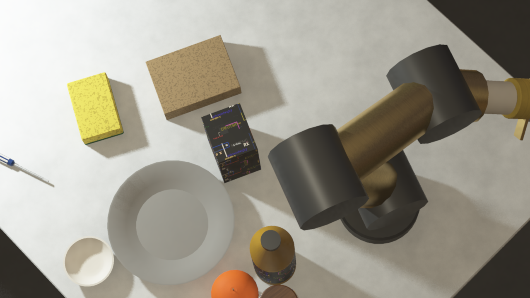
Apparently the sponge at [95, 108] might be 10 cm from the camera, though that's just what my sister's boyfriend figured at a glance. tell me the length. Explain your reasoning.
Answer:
Distance: about 211.3 cm
Edges: (86, 77), (103, 139)
Size in the image = sqrt((103 - 86)^2 + (139 - 77)^2) = 64 px
Focal length: about 1260 px
True size = distance * size in the image / focal length = 211.3 * 64 / 1260 = 10.7 cm
